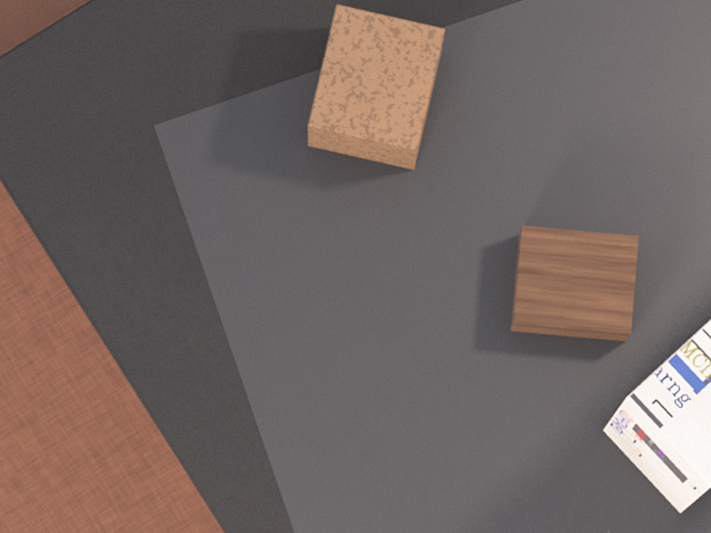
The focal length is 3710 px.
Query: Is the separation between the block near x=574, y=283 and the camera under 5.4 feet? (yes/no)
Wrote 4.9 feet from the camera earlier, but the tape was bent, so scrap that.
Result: no
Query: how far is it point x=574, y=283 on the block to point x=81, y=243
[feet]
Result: I'd say 0.9 feet.
